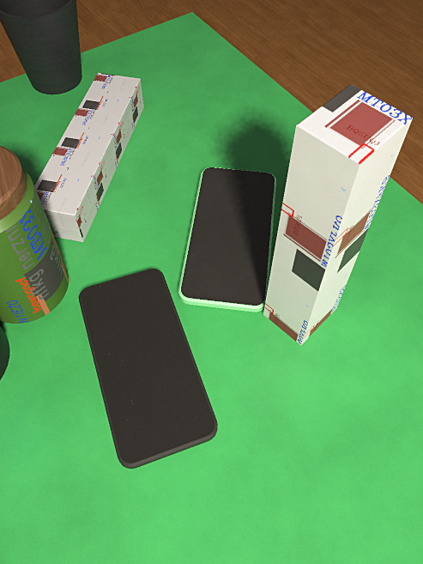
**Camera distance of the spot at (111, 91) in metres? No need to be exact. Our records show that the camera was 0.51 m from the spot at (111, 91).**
0.51 m

